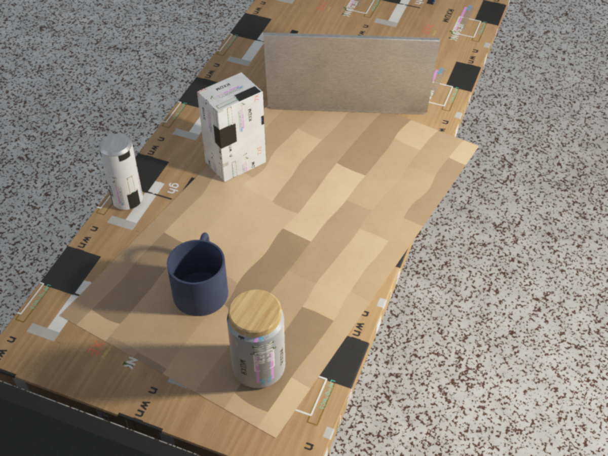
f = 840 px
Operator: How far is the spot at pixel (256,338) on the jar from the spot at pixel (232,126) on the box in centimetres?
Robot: 43.4 centimetres
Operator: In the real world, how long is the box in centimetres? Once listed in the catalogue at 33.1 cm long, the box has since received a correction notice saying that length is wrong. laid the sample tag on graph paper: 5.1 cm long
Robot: 17.4 centimetres
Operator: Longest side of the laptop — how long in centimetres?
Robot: 30.4 centimetres
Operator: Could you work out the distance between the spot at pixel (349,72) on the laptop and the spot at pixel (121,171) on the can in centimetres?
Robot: 45 centimetres
